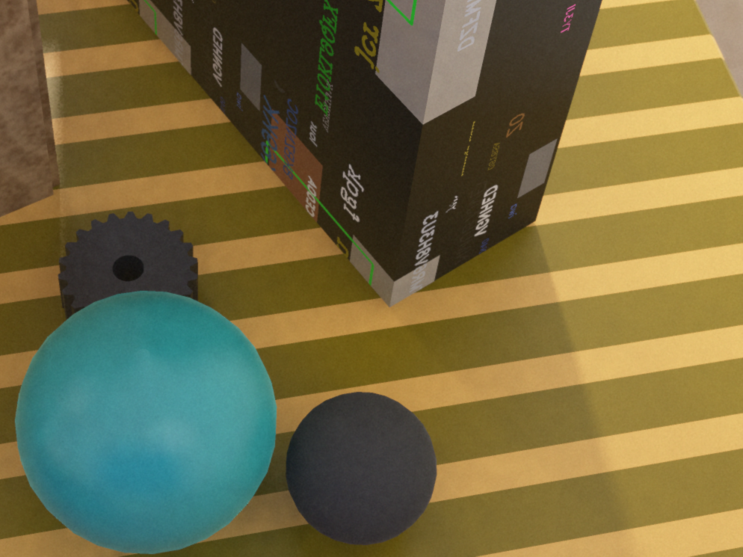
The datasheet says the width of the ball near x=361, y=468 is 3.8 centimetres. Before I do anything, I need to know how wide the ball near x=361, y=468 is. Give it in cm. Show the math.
Actual span = 3.8 cm (as stated)
There's nothing to calculate: the width is 3.8 cm.
